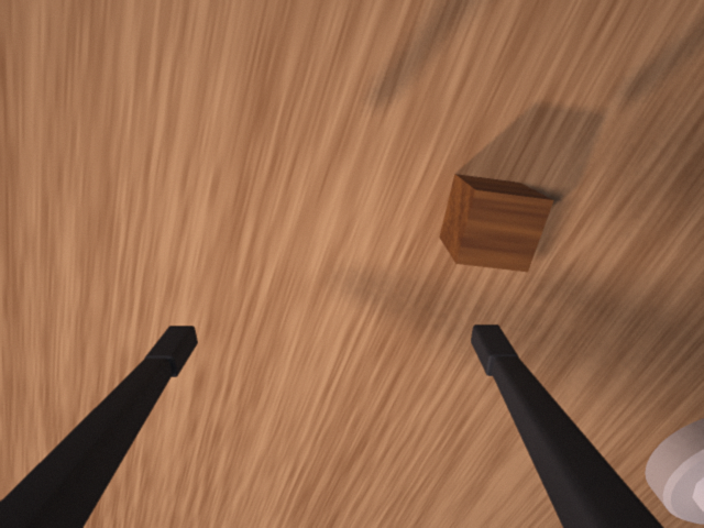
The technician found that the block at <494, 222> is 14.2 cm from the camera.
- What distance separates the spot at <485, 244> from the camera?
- About 14.6 cm.
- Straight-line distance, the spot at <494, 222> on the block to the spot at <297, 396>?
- About 14.3 cm.
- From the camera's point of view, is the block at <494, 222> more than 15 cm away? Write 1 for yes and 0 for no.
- 0
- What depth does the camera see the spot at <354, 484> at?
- About 24.7 cm.
